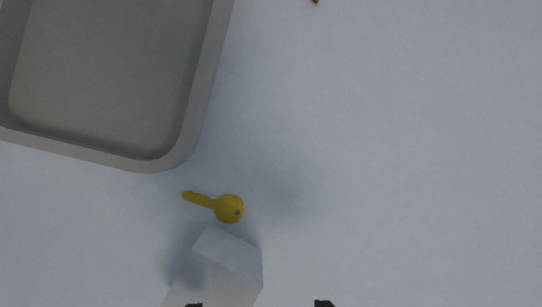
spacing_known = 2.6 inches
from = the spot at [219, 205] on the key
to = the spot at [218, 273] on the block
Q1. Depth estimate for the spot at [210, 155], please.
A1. The camera is 9.1 inches from the spot at [210, 155].

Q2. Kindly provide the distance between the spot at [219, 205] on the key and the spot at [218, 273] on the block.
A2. 2.6 inches

